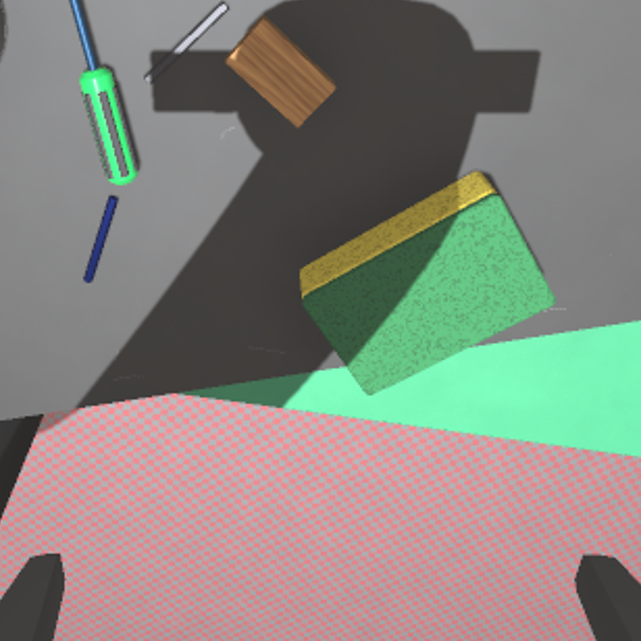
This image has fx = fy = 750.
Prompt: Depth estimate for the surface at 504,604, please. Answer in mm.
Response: ~1691 mm

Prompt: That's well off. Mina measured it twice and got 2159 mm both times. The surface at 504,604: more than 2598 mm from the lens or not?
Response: nope

